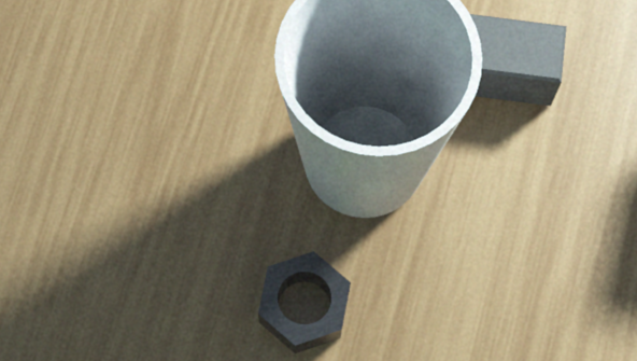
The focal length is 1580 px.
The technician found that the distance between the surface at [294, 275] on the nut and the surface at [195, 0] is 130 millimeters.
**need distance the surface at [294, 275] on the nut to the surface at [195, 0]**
The answer is 130 millimeters.

